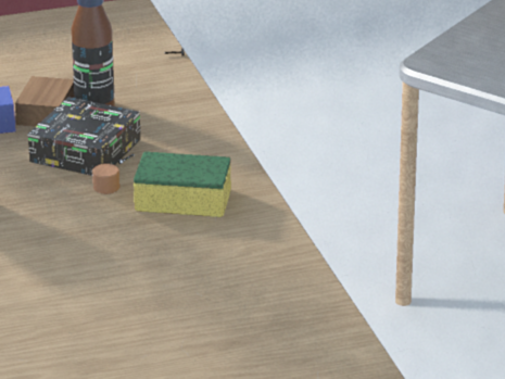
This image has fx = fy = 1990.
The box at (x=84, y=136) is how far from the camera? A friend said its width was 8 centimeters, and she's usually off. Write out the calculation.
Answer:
Real span ≈ 11.3 cm
Edge pixels: (35, 127), (133, 147)
Apparent span = sqrt((133 - 35)^2 + (147 - 127)^2) = 100 px
Depth = focal length * real span / apparent span = 1990 * 11.3 / 100 = 224.9 cm
